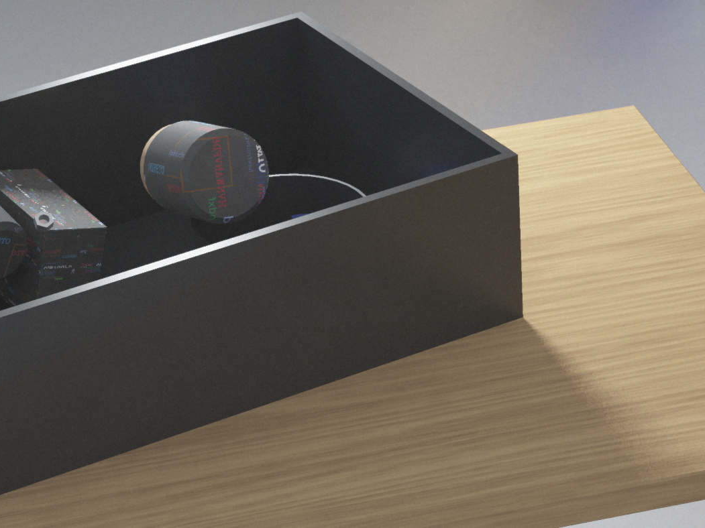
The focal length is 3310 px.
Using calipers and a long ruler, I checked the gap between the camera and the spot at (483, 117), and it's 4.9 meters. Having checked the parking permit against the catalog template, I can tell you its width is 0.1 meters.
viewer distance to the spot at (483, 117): 4.9 meters
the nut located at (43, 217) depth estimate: 3.04 meters
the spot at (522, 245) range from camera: 3.2 meters
